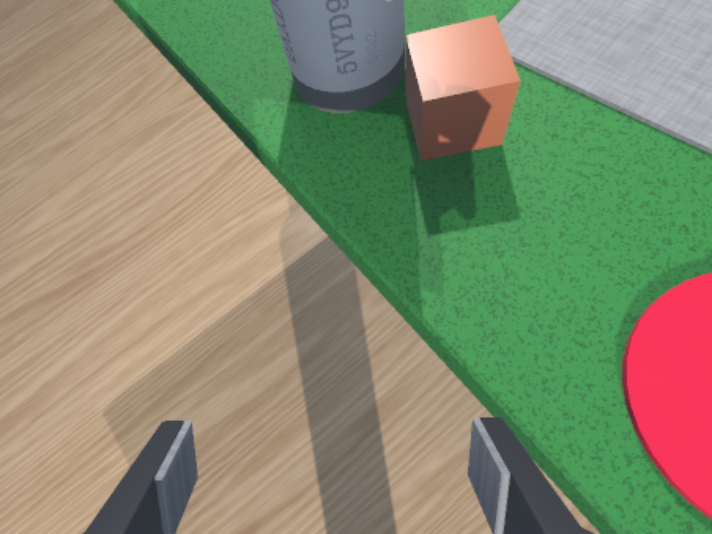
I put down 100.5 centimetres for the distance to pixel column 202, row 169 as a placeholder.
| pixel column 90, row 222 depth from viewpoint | 105.9 centimetres |
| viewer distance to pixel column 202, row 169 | 108.6 centimetres |
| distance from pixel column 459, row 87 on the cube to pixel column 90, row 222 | 110.1 centimetres |
